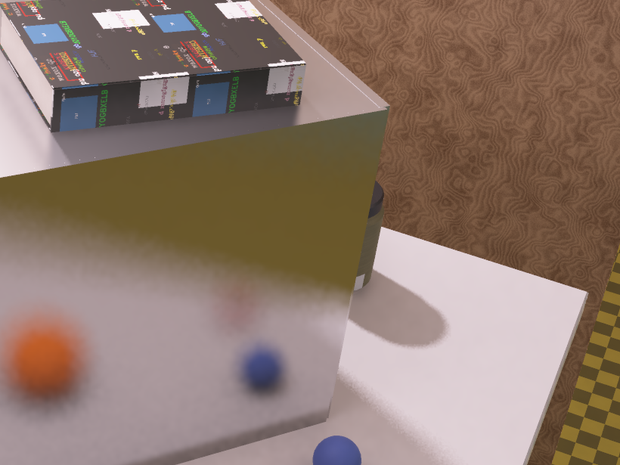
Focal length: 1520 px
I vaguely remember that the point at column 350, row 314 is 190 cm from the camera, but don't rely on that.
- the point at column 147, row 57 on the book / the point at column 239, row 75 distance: 7 cm
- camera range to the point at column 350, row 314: 145 cm
